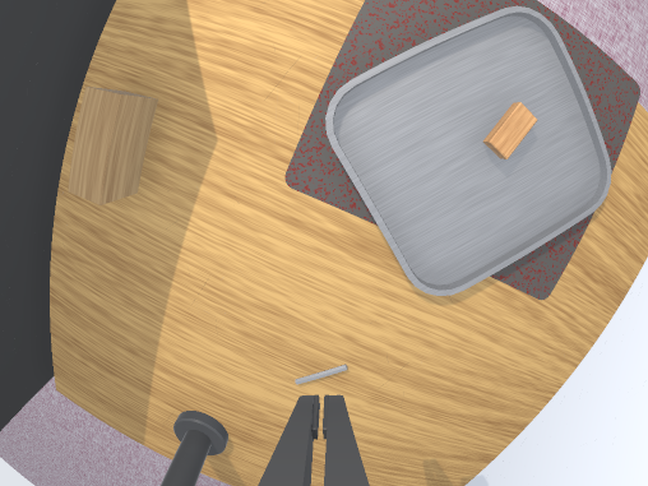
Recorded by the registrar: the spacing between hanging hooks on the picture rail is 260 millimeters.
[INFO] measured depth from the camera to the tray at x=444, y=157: 329 millimeters
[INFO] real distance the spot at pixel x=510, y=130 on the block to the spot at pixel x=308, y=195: 219 millimeters
